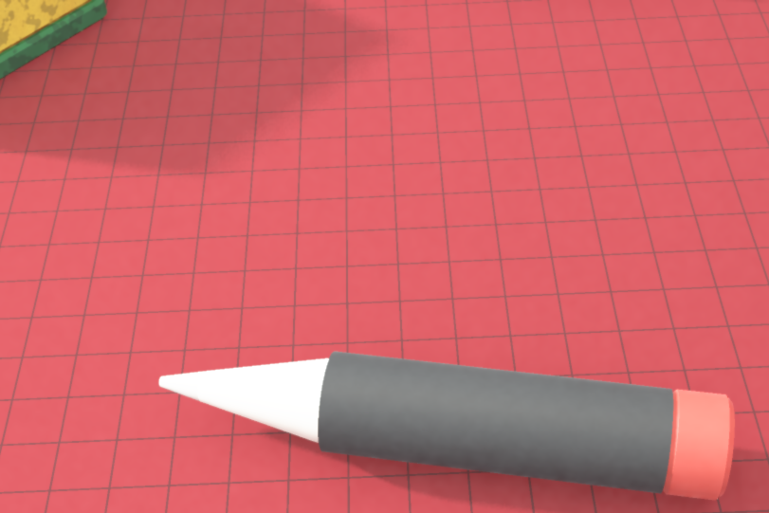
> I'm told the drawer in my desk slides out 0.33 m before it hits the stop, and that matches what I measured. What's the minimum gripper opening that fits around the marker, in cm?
1.8
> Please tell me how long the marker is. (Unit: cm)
10.3
